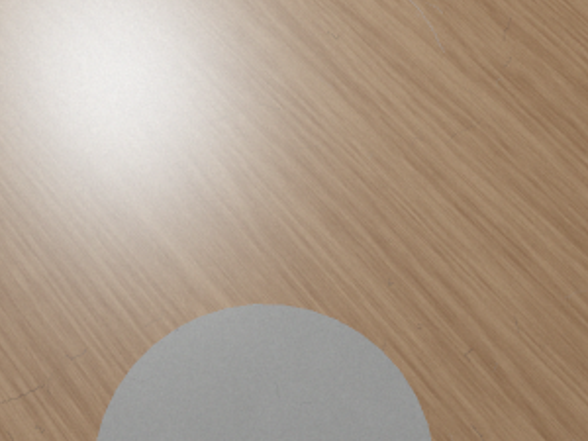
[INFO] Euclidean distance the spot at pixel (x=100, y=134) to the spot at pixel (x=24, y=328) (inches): 3
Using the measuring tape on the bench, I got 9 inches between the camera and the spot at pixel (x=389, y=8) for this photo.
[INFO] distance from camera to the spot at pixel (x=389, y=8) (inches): 9
